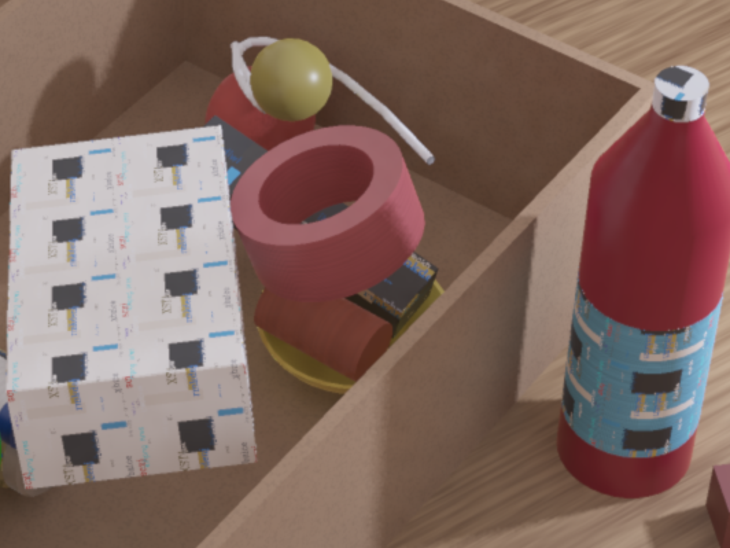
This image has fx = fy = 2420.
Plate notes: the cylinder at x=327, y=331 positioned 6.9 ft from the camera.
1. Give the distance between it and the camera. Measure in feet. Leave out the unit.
6.9
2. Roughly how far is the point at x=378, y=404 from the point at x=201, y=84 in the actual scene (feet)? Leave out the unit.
2.2
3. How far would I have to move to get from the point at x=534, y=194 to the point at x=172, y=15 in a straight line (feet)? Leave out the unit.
1.4
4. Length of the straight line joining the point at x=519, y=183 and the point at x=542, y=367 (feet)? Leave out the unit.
0.7
